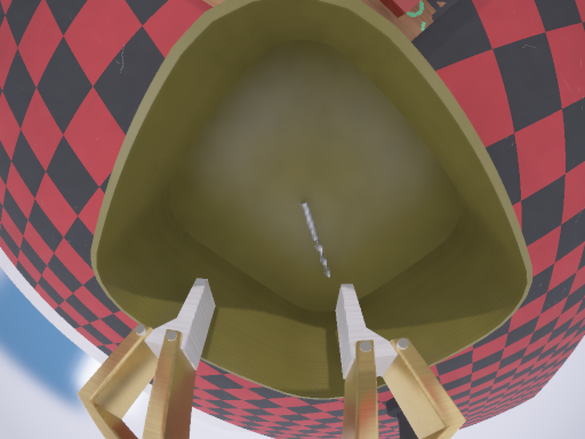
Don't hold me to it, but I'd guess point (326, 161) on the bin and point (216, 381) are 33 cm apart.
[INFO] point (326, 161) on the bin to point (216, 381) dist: 34 cm.
